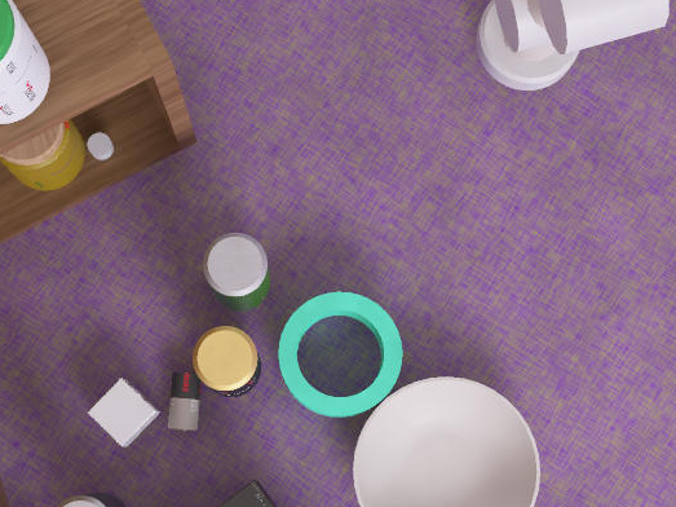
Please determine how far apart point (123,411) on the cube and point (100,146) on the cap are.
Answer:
roughly 9.3 in
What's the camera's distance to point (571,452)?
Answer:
roughly 54.9 in
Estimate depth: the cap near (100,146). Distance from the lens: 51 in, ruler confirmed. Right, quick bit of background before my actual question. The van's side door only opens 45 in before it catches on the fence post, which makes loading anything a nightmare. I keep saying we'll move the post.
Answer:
51 in
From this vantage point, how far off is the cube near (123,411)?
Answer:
roughly 49.6 in
